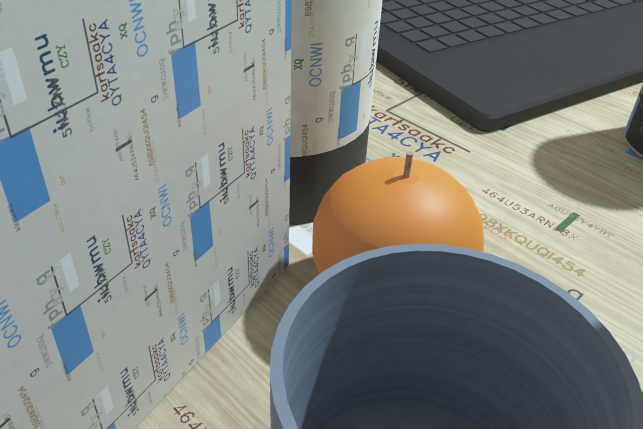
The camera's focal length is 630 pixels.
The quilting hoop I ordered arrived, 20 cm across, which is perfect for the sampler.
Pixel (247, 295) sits 25.9 cm from the camera.
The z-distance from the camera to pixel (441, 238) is 22.3 cm.
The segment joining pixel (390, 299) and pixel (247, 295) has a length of 8.5 cm.
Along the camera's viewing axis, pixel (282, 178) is 24.9 cm out.
